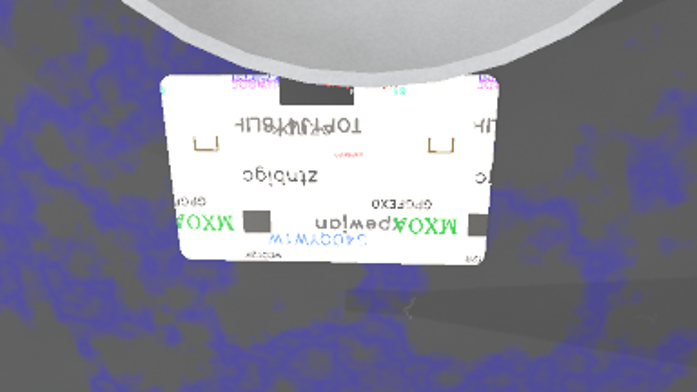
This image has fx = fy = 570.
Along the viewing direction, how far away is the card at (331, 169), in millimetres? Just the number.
152
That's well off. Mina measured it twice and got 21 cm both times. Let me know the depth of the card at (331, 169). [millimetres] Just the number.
210
